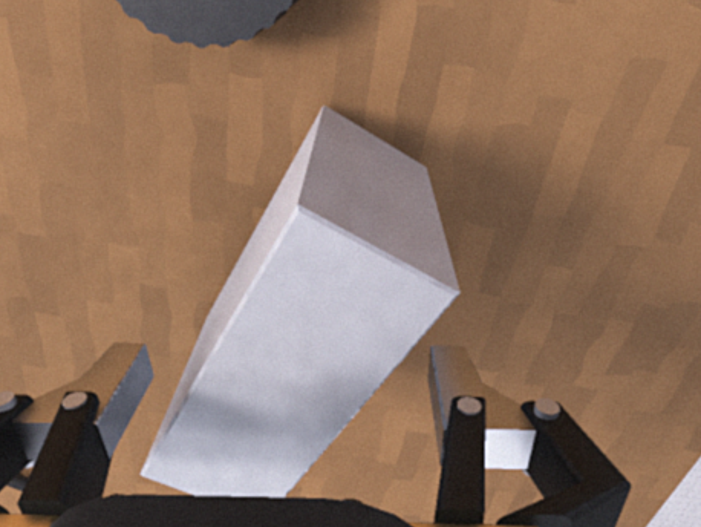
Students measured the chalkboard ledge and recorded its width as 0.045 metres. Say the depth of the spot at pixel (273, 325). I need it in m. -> Around 0.105 m
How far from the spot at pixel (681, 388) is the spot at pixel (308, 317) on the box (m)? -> Around 0.172 m
